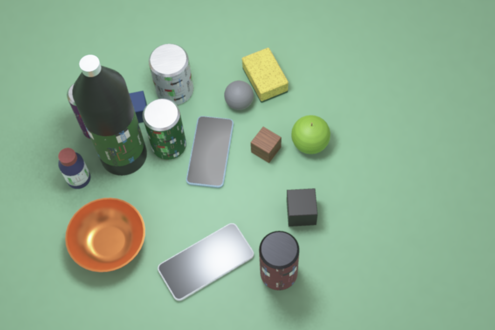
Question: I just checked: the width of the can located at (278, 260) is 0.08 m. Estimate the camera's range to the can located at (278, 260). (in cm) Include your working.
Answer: Actual size ≈ 8.0 cm (as stated)
Opposite edges: (259, 260), (298, 260)
Apparent size = 298 - 259 = 39 px
Focal length ≈ 790 px
Depth = focal length · actual size / apparent size = 790 · 8.0 / 39 = 162.1 cm
